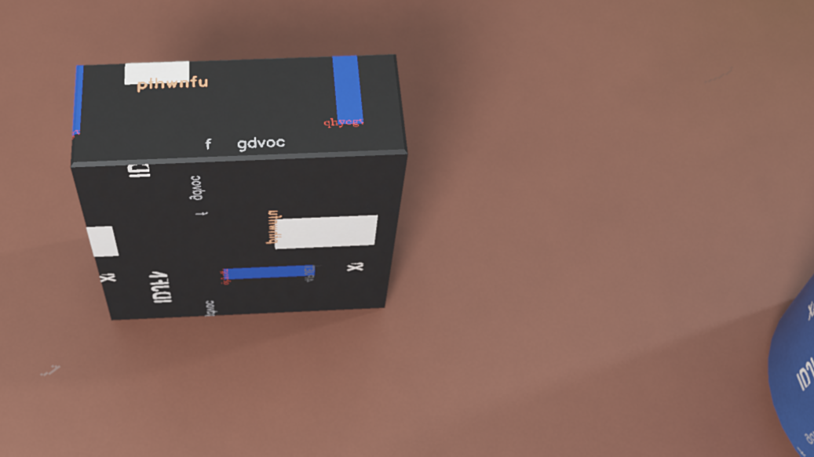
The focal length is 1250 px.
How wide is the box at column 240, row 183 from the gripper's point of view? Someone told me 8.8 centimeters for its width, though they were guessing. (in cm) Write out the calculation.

Distance ≈ 28.6 cm
Endpoints: (77, 193), (402, 181)
Size in the image = √((402 − 77)² + (193 − 181)²) = 325 px
Real size = distance × size in the image / focal length = 28.6 × 325 / 1250 = 7.4 cm
